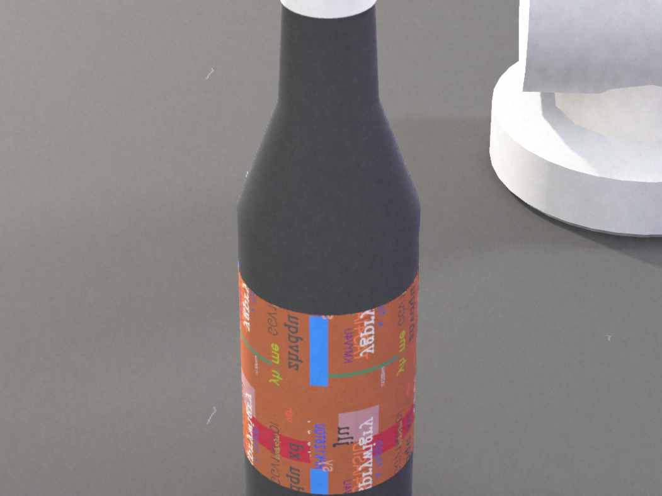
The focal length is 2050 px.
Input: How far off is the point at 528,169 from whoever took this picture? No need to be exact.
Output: Around 91 cm.
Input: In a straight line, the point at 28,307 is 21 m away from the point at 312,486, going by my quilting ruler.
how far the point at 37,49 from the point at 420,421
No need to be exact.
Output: Around 36 cm.
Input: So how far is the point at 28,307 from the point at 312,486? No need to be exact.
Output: I think there's been a mix-up: it looks like 21 cm, not 21 m.
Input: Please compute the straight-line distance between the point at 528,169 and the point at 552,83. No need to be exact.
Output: Around 4 cm.
